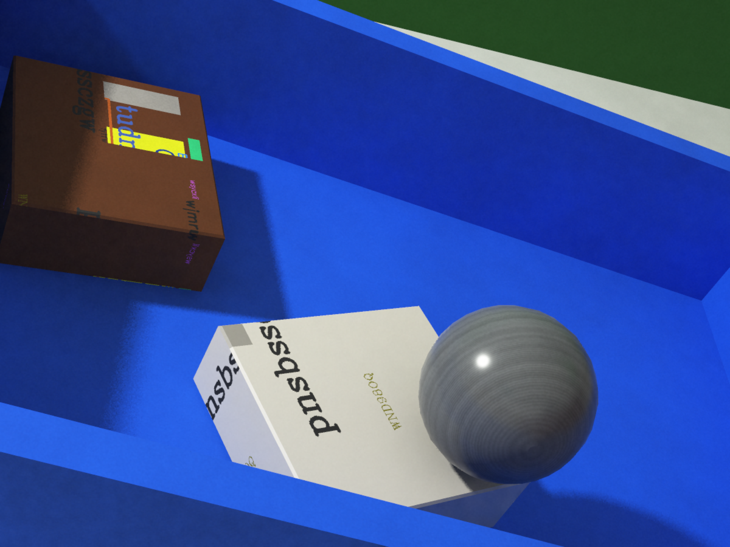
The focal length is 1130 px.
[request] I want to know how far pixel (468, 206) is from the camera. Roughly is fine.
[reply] approx. 52 cm
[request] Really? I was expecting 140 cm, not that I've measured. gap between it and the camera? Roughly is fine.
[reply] approx. 52 cm
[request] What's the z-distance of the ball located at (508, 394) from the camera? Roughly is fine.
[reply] approx. 33 cm
